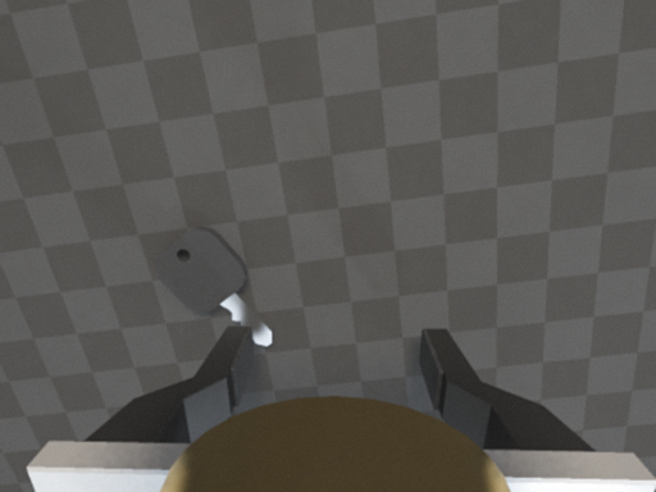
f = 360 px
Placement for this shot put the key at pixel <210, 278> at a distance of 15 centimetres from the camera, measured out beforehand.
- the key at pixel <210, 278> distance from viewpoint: 15 centimetres.
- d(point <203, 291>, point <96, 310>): 5 centimetres.
